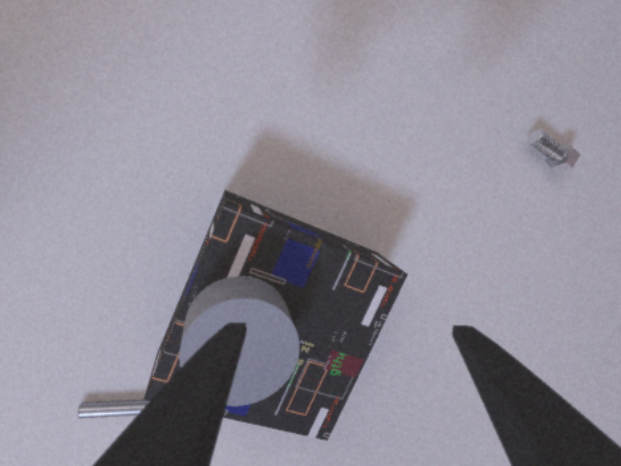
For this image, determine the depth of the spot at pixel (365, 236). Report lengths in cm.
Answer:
approx. 27.4 cm
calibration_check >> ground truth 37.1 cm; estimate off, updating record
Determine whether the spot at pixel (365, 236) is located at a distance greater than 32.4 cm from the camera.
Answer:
yes
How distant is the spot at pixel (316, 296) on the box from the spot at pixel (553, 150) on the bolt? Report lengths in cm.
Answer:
approx. 27.2 cm
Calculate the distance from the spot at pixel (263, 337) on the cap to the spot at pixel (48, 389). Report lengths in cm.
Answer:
approx. 22.1 cm
